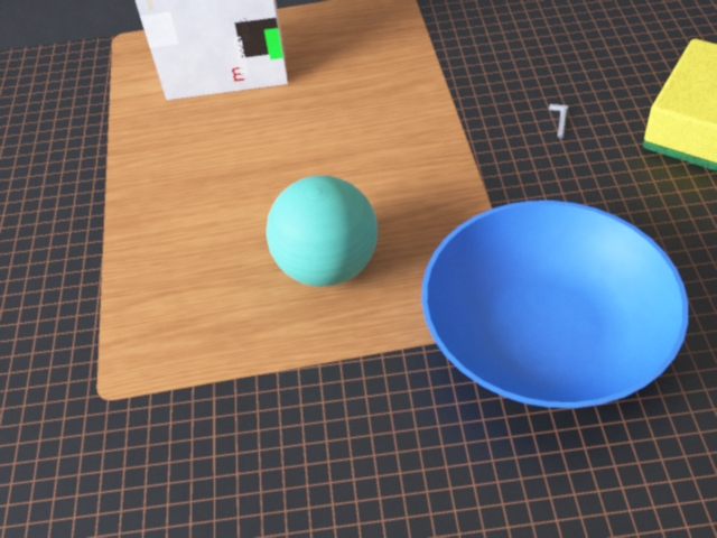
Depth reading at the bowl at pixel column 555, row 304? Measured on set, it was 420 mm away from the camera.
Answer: 420 mm
